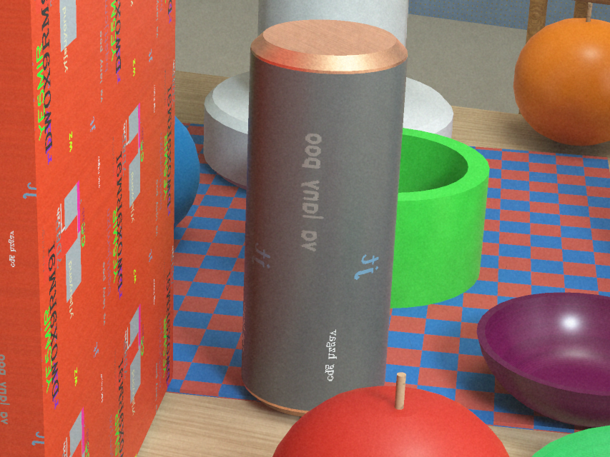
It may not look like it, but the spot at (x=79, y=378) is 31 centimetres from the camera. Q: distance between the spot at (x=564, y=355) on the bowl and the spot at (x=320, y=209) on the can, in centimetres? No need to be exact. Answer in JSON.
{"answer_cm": 10}

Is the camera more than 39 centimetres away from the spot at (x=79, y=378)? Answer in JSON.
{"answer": false}

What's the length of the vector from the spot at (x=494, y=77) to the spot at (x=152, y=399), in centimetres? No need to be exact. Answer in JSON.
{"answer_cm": 224}

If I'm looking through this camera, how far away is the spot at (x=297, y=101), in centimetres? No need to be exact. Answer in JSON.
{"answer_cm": 36}

